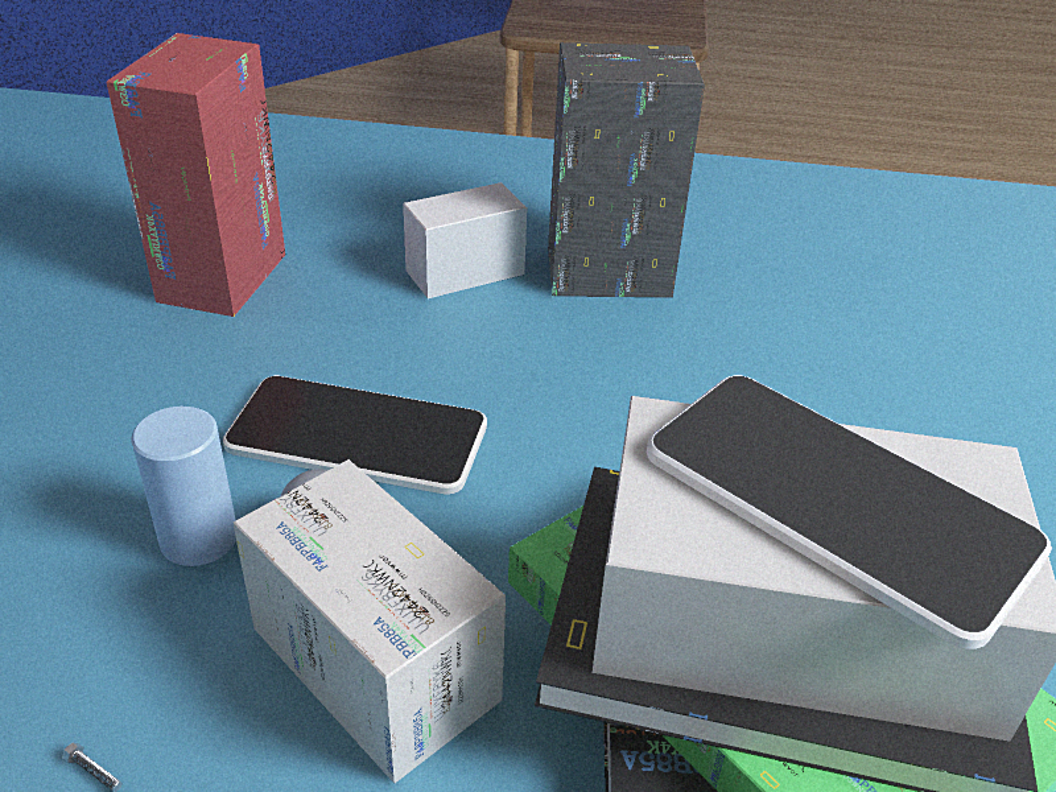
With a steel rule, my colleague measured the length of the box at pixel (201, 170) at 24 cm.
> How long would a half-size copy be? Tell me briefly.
Going by the figure you gave, it's 12 cm.
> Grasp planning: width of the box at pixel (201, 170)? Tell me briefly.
13.1 cm
